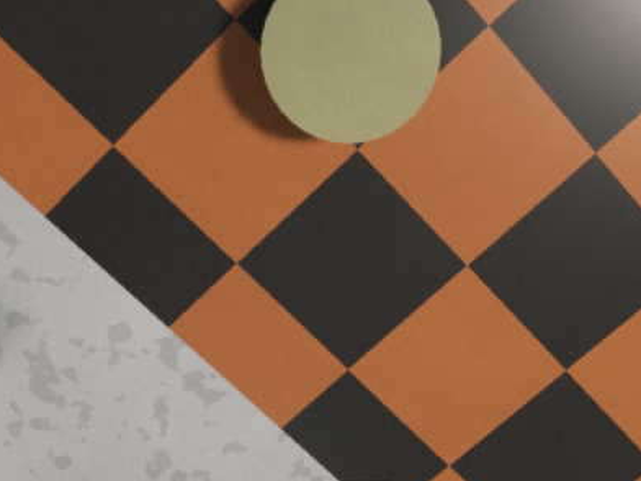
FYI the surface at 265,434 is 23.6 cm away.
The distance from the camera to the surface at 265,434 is 23.6 cm.
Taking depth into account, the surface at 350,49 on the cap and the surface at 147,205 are 7 cm apart.
